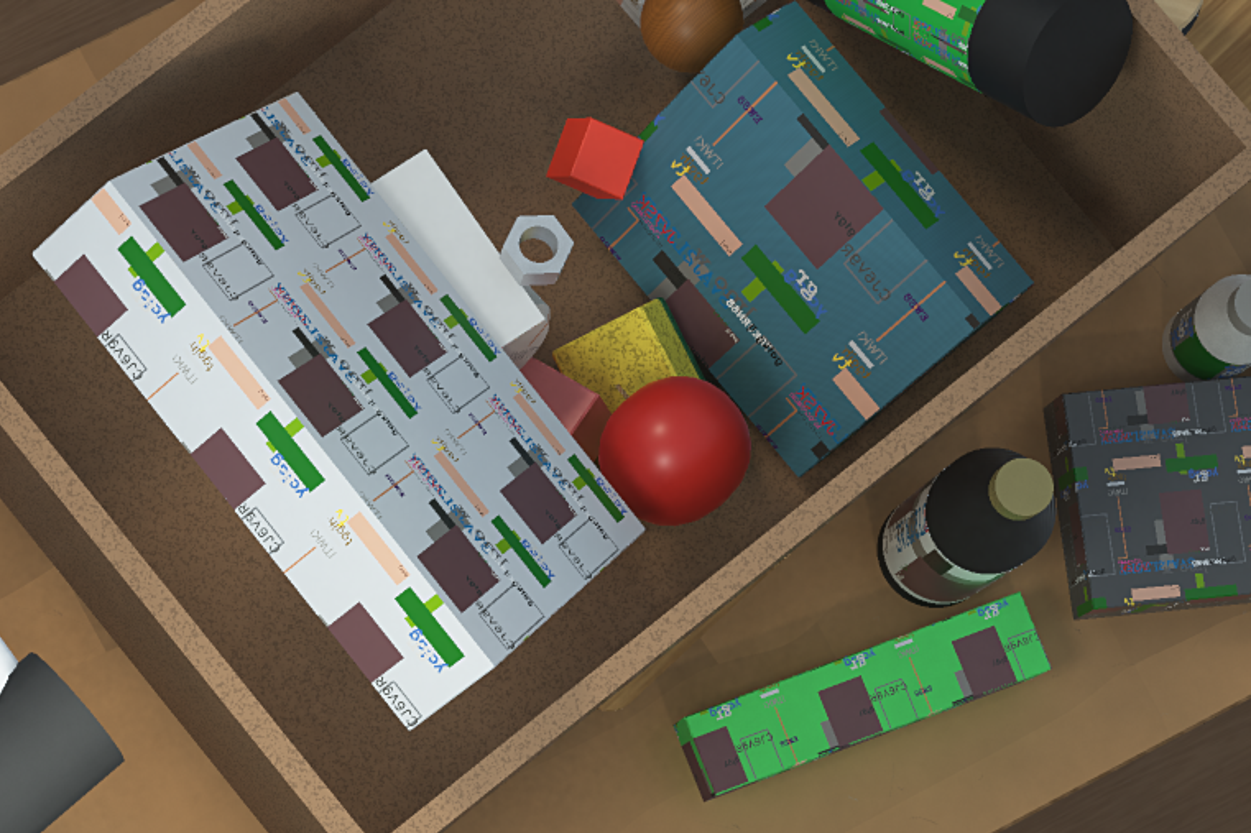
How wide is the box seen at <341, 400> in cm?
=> Around 29 cm across.
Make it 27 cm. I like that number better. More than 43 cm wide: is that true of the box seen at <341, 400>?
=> No.
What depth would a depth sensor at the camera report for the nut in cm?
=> Roughly 184 cm from the viewpoint.
